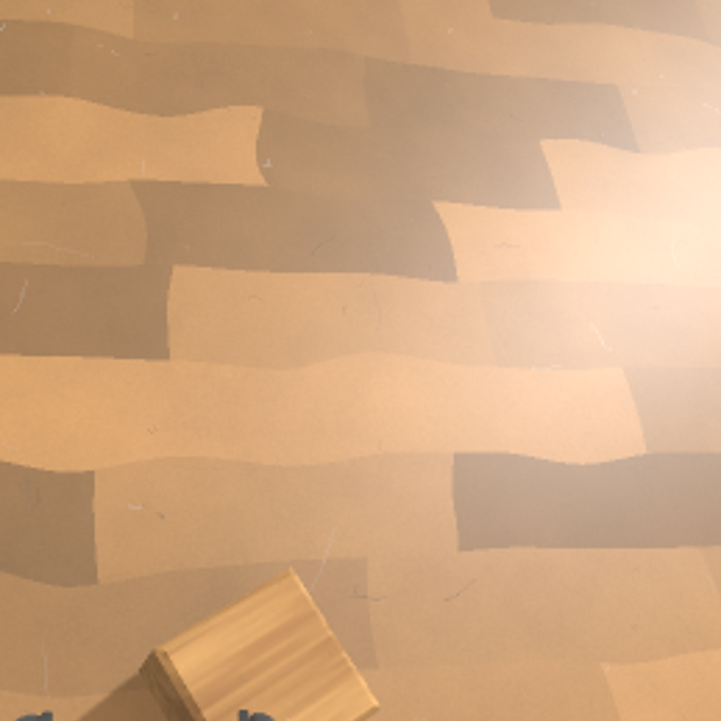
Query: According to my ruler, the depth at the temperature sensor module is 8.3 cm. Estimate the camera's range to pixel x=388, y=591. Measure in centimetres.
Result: Estimated at 17.1 cm.
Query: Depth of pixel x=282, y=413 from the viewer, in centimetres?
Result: About 18.4 cm from the camera.
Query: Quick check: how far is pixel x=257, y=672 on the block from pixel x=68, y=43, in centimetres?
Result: I get 17.1 cm.
